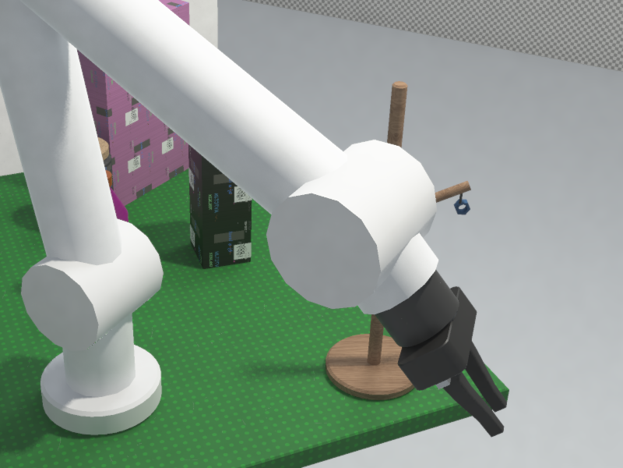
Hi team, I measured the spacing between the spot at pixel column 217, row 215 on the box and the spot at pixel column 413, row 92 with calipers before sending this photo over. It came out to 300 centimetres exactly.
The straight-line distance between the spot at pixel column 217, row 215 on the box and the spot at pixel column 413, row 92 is 300 centimetres.
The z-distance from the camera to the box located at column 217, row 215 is 144 centimetres.
